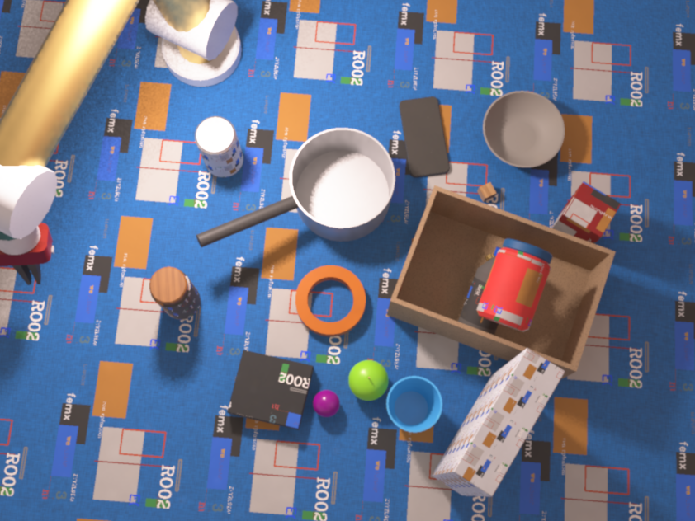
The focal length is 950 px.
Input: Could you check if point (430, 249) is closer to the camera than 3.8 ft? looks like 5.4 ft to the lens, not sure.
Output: No.
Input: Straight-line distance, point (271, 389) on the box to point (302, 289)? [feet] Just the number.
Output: 0.6
